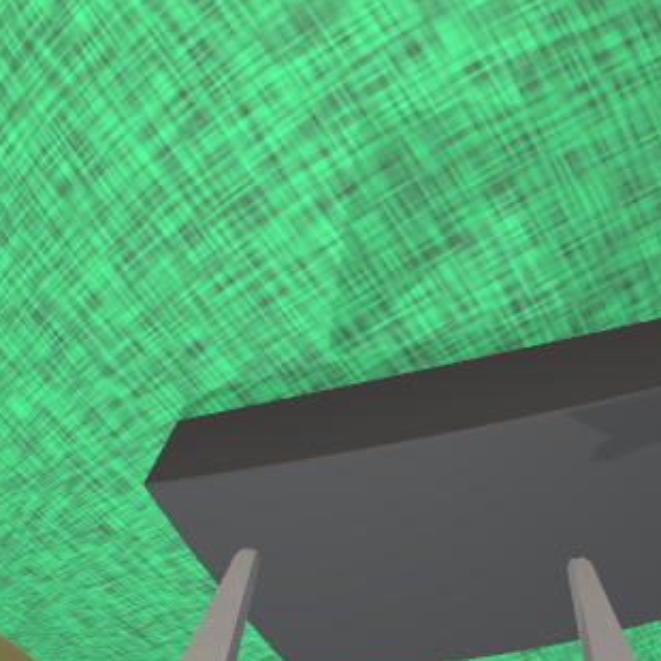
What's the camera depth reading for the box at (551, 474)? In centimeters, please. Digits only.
11.8
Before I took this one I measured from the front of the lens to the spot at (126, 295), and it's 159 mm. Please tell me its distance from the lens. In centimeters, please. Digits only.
15.9
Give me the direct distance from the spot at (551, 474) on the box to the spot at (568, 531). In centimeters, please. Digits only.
2.5
